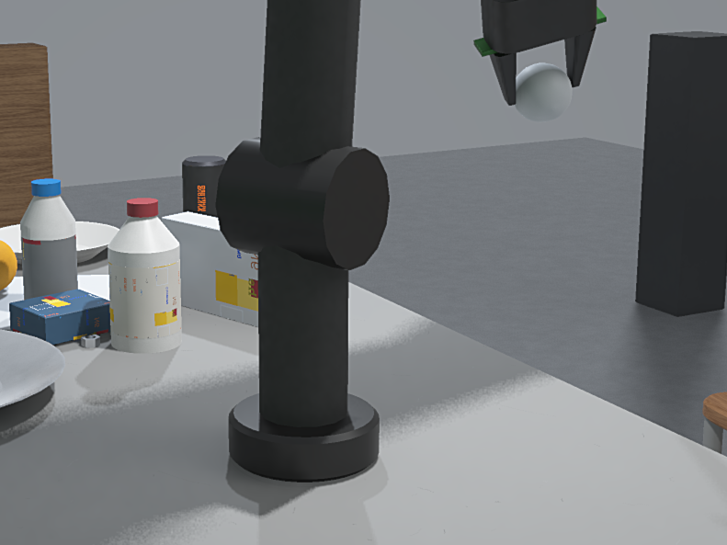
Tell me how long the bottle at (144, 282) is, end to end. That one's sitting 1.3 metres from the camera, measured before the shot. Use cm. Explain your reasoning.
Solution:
Depth = 130.0 cm (your figure)
Endpoints: (142, 198), (147, 353)
Size in the image = √((147 - 142)² + (353 - 198)²) = 155 px
Focal length ≈ 1330 px
Actual size = depth · size in the image / focal length = 130.0 · 155 / 1330 = 15.2 cm
